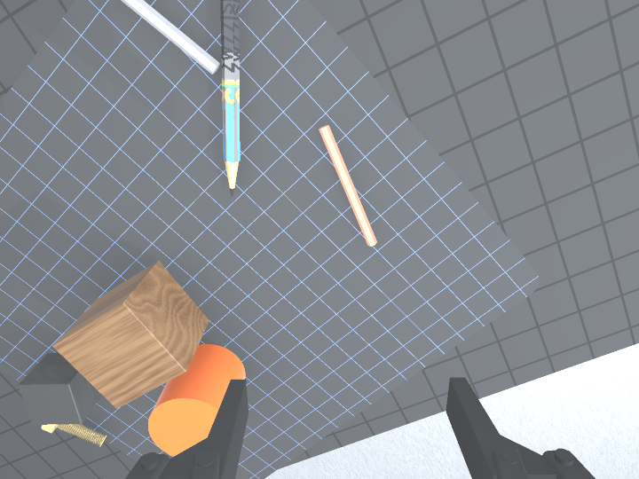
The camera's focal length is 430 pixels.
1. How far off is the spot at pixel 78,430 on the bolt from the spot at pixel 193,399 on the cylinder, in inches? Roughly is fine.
5 in
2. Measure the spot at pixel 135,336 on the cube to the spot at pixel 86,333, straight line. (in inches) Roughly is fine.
1 in
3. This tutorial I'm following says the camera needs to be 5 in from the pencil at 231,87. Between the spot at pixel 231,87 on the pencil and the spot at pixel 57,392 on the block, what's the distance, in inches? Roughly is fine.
8 in
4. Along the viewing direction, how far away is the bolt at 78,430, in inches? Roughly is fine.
11 in
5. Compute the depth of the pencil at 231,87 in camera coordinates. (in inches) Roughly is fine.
8 in
